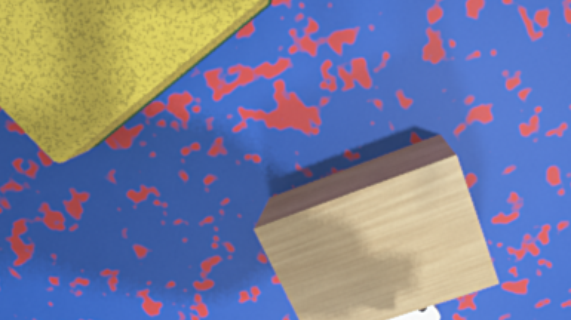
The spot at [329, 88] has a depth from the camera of 7 in.
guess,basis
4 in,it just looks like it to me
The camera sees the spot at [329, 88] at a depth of 7 in.
